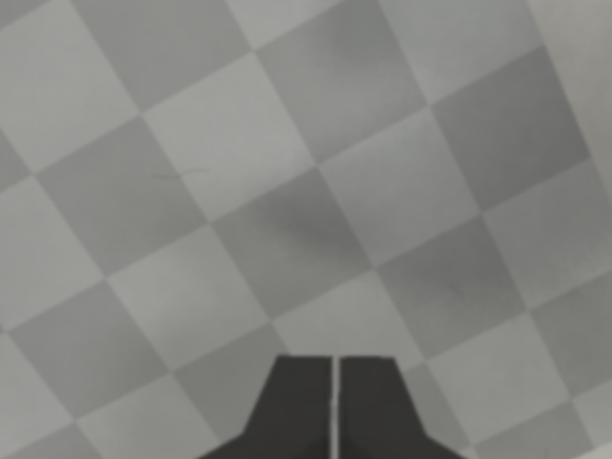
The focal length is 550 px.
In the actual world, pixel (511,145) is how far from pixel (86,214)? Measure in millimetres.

141

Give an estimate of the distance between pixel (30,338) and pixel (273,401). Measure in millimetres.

164

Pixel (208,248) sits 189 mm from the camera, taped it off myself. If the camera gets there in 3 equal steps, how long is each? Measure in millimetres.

63

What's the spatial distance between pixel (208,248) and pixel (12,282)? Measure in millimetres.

67

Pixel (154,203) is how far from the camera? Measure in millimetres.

185

